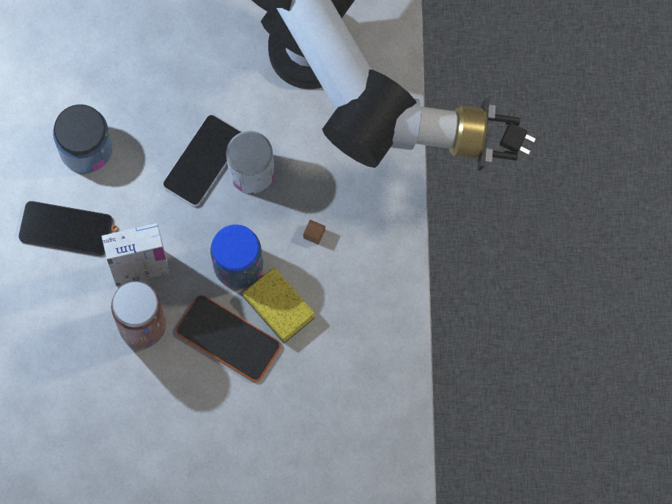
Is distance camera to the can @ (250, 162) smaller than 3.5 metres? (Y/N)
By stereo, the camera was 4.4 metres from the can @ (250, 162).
N
